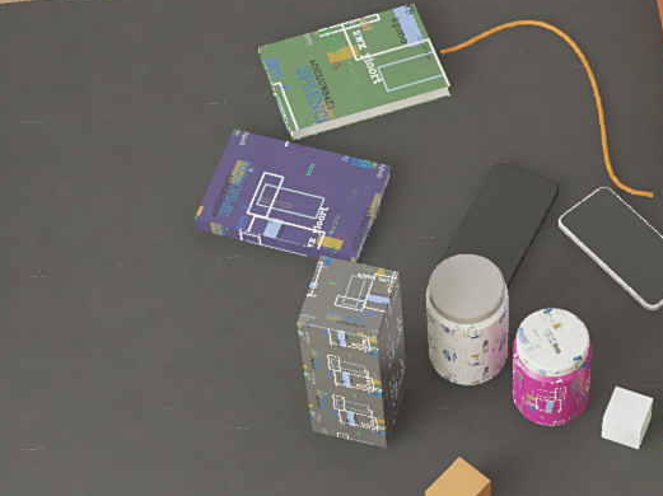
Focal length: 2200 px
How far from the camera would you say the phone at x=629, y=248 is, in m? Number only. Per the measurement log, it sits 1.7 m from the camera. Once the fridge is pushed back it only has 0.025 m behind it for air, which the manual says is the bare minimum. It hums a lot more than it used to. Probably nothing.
1.7
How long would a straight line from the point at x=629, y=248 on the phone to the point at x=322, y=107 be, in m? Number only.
0.28
